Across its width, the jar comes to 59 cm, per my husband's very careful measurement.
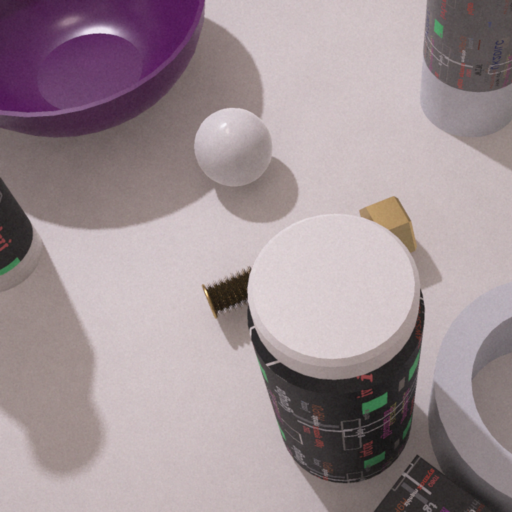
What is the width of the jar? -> 59 cm can't be right. It looks like about 59mm.
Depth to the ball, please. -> 438mm
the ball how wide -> 42mm
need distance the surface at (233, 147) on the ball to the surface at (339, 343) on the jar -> 202mm
